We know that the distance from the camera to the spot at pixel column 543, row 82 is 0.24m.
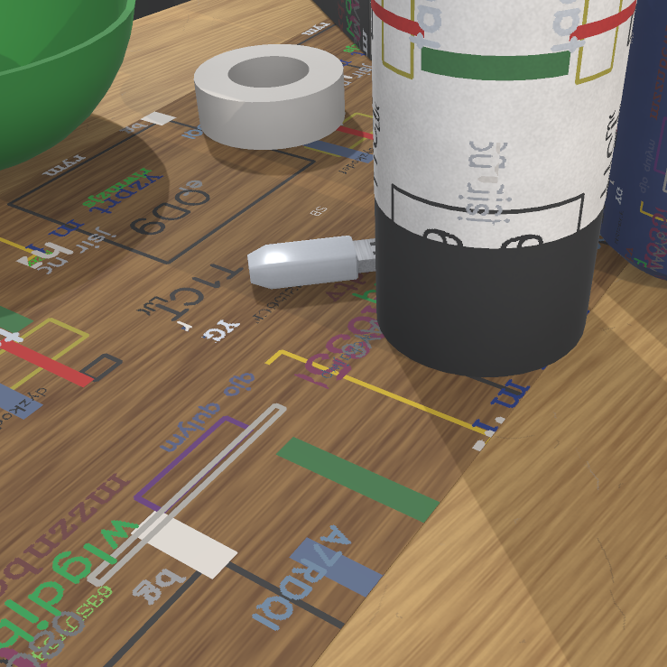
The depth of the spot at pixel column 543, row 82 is 0.24m.
